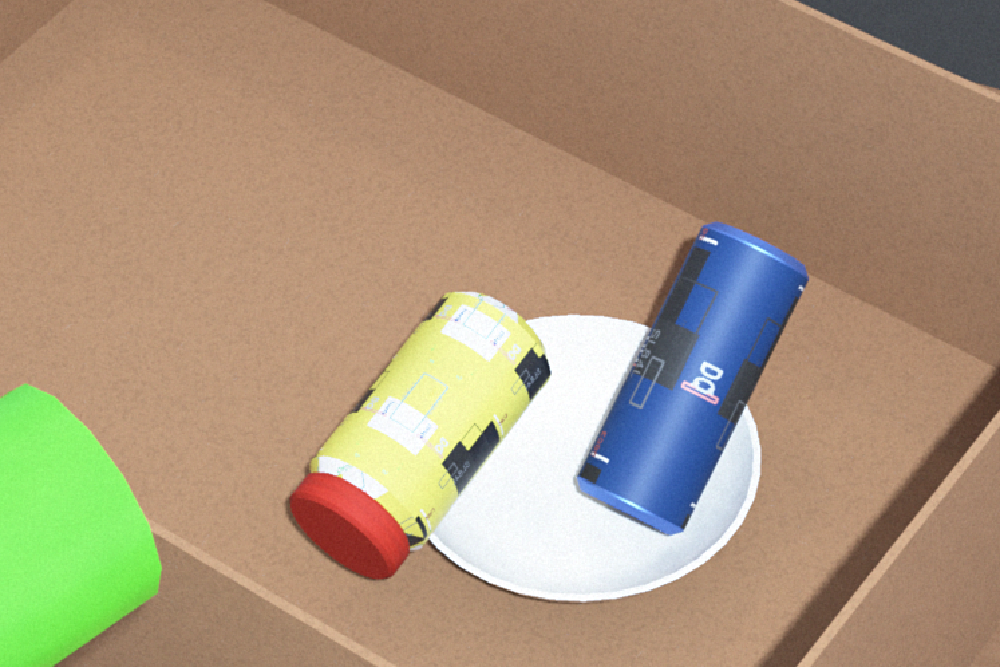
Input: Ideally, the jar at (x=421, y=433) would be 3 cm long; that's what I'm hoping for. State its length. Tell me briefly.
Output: I'd put the jar at (x=421, y=433) at 13 cm.
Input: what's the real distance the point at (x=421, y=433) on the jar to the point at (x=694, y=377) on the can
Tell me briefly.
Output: Somewhere around 13 cm.
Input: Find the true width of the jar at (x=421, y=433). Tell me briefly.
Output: Around 6 cm, I'd say.
